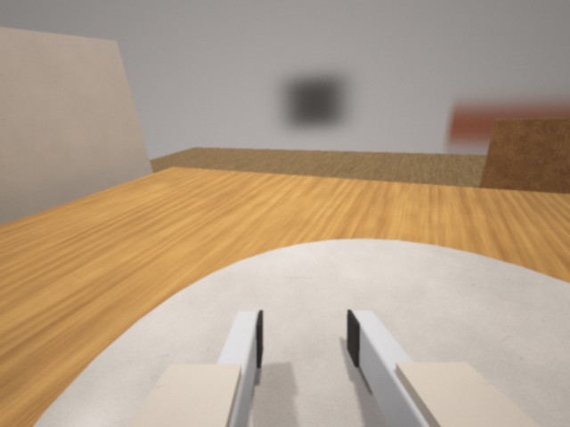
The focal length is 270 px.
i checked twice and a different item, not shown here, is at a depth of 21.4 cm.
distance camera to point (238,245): 23.5 cm
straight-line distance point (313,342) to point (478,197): 25.9 cm
